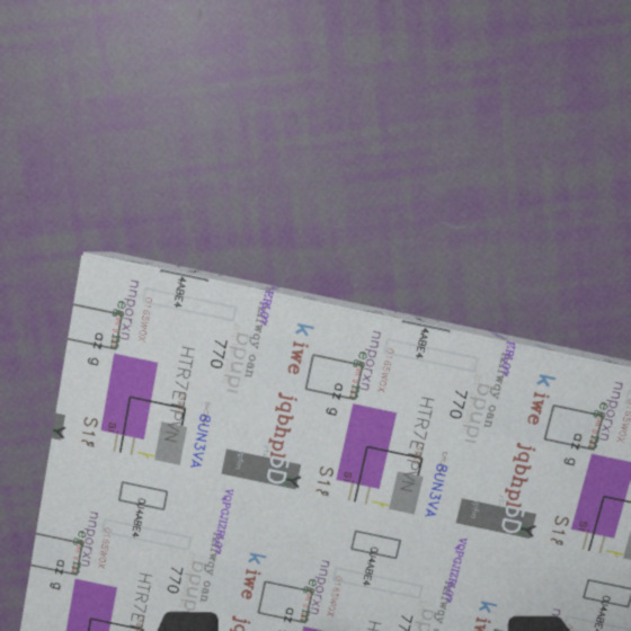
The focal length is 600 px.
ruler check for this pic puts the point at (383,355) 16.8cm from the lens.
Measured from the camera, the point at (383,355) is 16.8cm away.
